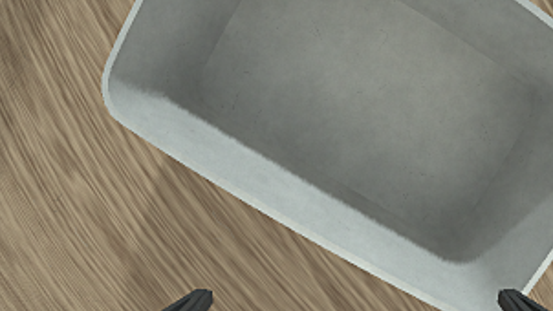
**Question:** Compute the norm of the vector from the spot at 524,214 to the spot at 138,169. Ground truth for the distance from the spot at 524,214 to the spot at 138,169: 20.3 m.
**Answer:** 20.3 m can't be right. It looks like about 20.3 centimetres.

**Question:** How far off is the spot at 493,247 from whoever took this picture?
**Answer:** 14.7 centimetres.

